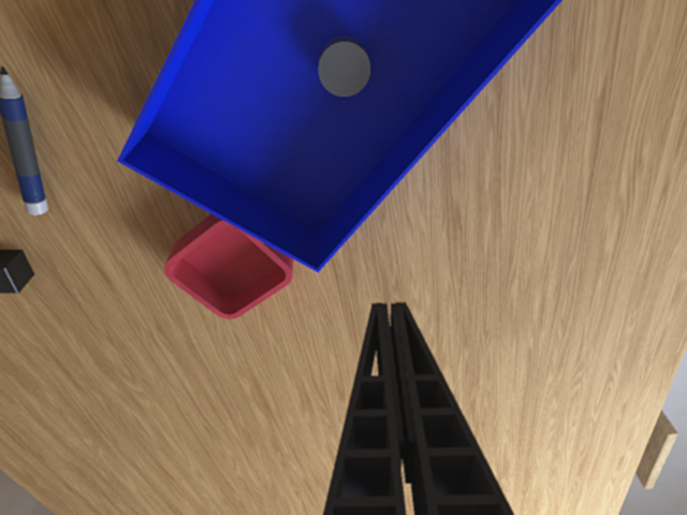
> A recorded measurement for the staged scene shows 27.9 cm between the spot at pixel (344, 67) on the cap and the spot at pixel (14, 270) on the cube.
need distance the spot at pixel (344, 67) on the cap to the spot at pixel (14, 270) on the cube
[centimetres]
27.9
